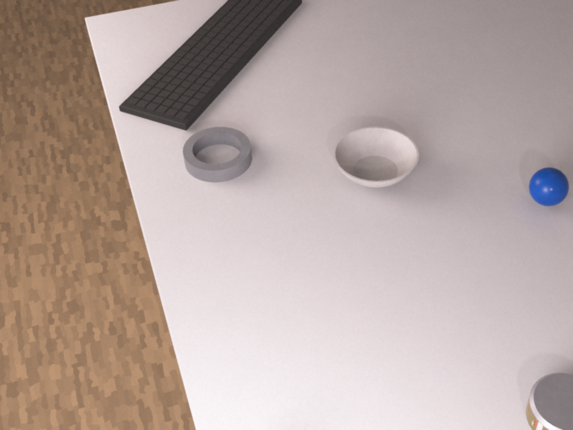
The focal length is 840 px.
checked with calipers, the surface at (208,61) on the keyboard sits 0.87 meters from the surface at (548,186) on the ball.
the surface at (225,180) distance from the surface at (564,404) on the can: 0.81 meters
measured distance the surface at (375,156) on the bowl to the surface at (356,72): 0.32 meters
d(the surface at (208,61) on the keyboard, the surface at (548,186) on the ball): 0.87 meters
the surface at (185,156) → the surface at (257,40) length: 0.47 meters
